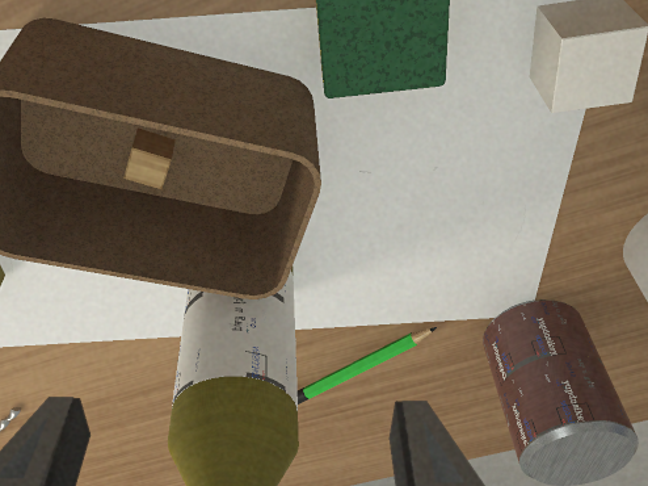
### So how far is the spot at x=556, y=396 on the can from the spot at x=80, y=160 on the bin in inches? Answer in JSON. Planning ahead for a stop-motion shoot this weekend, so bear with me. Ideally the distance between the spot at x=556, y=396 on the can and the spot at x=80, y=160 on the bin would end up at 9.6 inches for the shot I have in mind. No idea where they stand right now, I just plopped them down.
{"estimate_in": 12.9}

